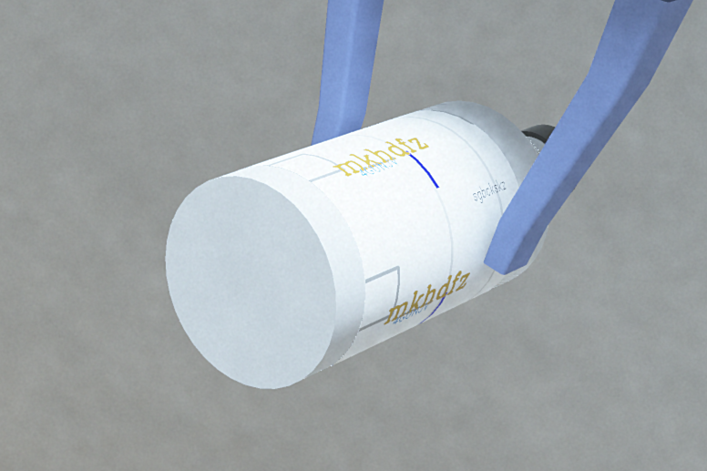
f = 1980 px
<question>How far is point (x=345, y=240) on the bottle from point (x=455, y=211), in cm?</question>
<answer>6 centimetres.</answer>
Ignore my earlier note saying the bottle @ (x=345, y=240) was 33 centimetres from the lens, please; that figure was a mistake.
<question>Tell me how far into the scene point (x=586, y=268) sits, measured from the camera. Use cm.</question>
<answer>107 centimetres.</answer>
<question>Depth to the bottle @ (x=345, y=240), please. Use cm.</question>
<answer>60 centimetres.</answer>
